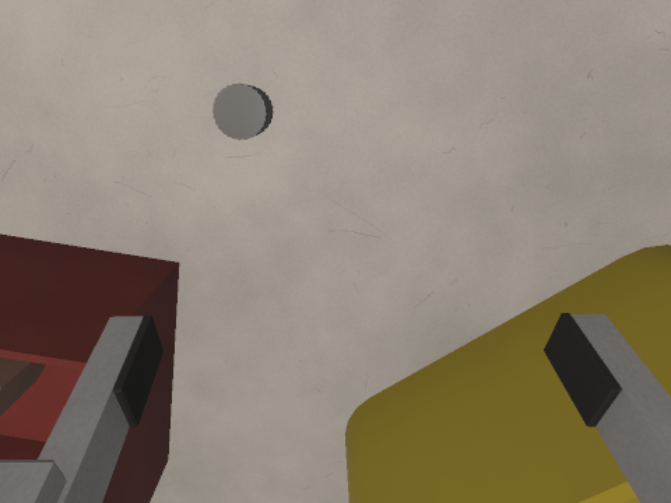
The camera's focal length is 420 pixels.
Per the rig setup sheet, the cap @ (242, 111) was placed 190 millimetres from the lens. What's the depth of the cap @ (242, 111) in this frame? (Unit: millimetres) 190 millimetres.
